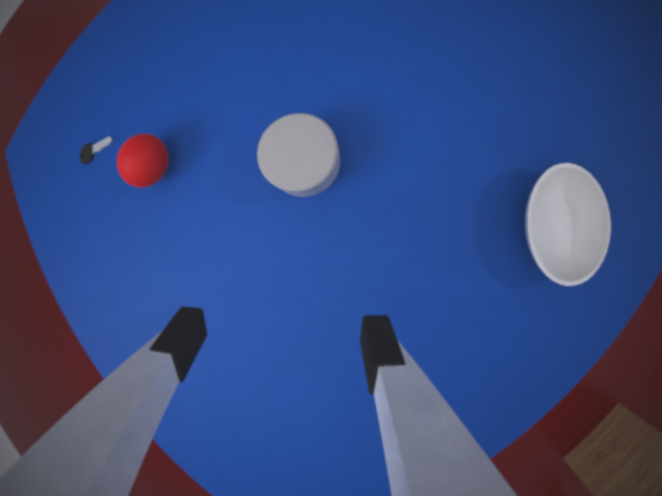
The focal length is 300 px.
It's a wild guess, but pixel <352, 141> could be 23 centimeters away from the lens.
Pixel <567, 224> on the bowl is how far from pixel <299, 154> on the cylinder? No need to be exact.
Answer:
Roughly 20 centimeters
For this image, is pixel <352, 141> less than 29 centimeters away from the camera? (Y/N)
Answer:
Y
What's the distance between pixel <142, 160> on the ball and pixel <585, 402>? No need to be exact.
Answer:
Roughly 198 centimeters
